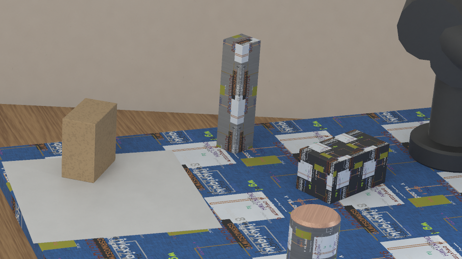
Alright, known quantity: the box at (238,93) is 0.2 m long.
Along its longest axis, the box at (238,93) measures 0.2 m.
